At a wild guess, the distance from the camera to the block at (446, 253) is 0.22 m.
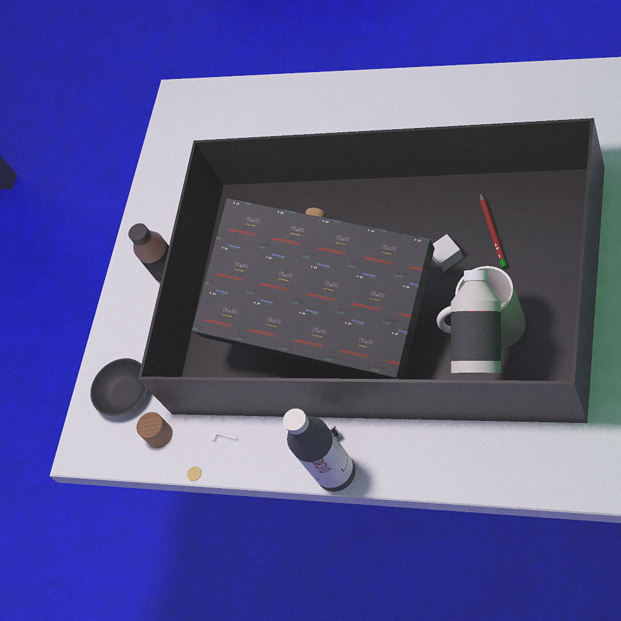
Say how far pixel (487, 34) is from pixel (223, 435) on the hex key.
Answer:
~1.35 m
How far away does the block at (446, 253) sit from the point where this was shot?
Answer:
~1.9 m
